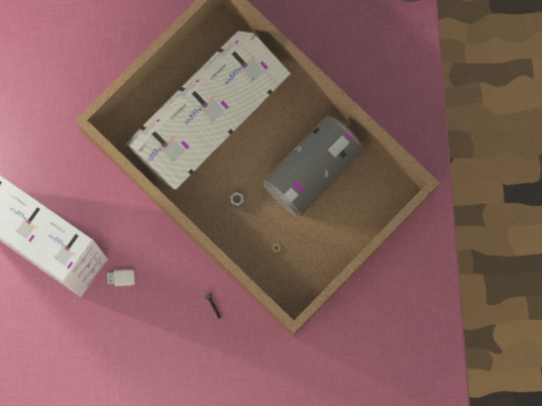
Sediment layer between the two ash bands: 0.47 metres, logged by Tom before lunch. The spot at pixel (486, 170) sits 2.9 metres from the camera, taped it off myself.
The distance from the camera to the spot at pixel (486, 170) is 2.9 metres.
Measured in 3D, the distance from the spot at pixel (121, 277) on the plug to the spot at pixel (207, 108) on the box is 0.25 metres.
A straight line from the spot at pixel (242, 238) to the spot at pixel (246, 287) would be 0.09 metres long.
